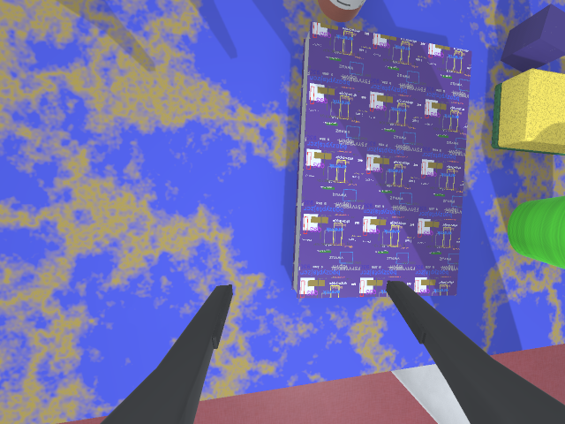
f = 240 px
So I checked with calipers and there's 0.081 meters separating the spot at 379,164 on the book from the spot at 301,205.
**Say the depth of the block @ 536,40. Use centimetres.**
22.9 cm

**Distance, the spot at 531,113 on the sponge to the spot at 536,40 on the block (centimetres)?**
7.1 cm

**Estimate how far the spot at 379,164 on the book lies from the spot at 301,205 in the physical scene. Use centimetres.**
8.1 cm

